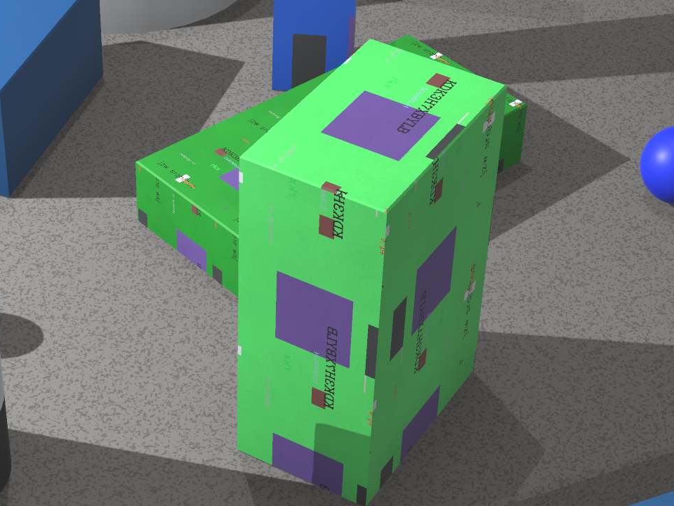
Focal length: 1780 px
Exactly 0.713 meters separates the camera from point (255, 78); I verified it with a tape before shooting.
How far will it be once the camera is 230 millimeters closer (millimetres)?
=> That would be 483 millimeters.
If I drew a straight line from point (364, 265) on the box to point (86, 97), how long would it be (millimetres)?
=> 250 millimeters
